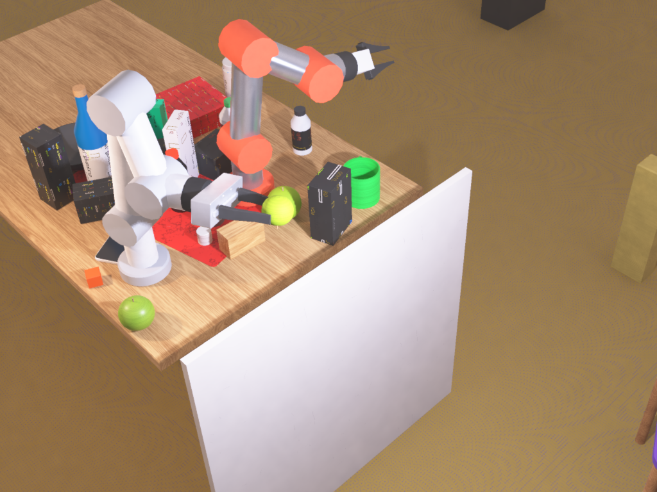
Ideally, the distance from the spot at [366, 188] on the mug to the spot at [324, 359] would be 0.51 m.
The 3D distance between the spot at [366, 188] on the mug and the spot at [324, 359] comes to 0.42 m.
